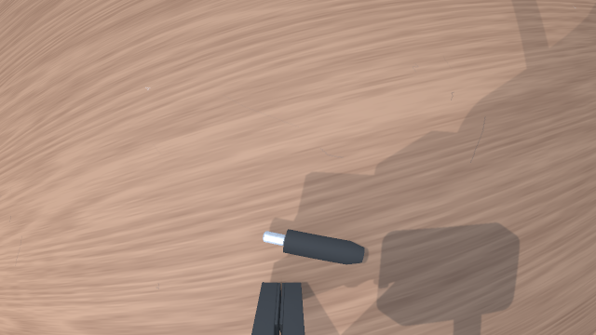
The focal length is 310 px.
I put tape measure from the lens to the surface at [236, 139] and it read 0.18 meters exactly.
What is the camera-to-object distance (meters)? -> 0.18 meters.
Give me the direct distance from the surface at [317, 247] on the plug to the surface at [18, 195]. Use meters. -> 0.259 meters.
